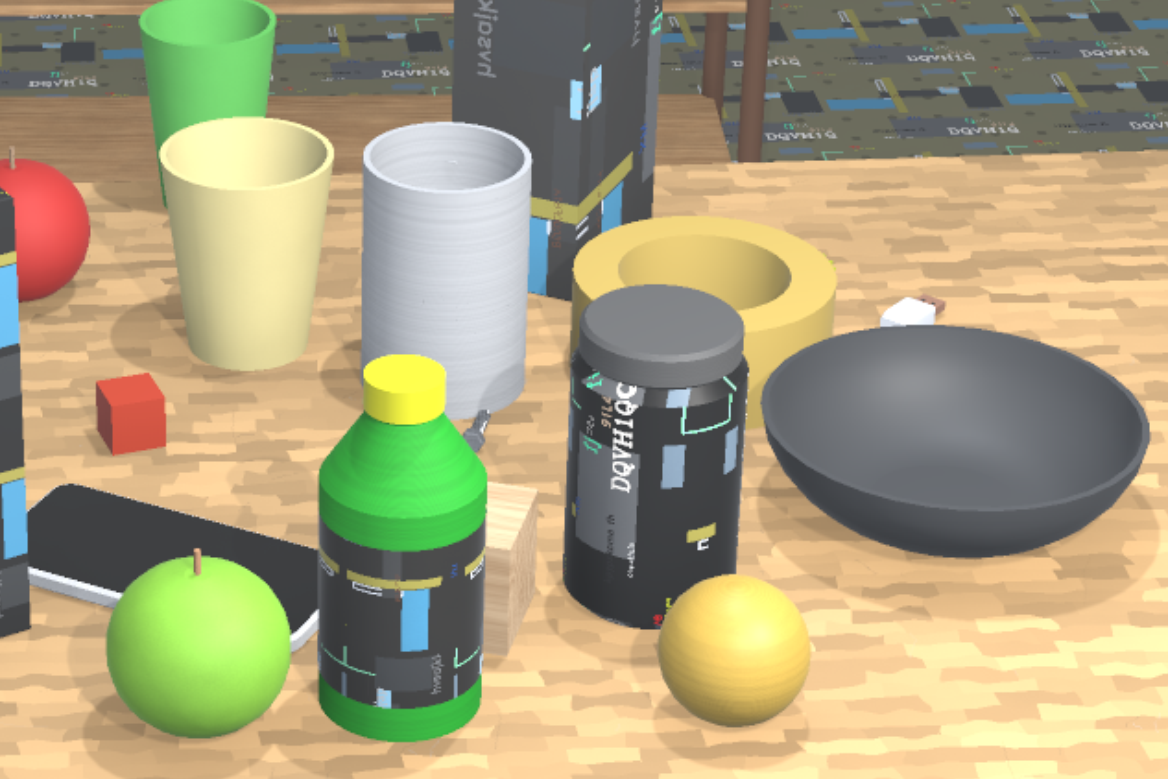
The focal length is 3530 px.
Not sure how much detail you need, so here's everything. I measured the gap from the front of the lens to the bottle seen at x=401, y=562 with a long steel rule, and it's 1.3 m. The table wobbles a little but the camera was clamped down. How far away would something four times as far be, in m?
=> It works out to 5.2 m.
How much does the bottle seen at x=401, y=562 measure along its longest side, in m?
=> The true length of the bottle seen at x=401, y=562, not its pixel size, is 0.15 m.
